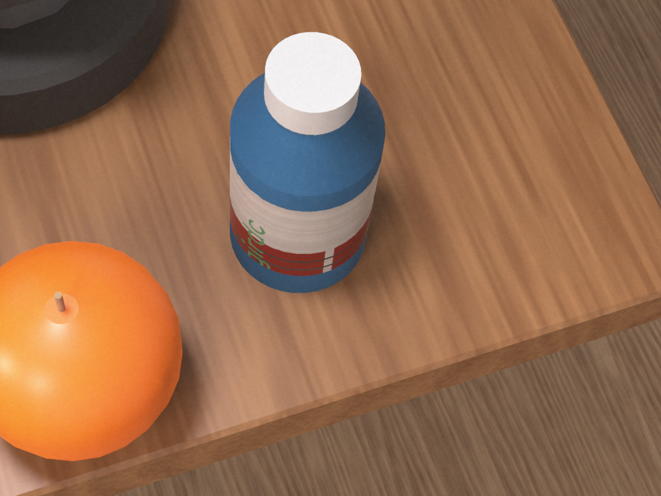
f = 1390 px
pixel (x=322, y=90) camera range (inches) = 16.8
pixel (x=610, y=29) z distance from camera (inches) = 63
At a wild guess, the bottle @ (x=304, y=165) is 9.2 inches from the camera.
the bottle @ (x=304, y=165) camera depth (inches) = 17.4
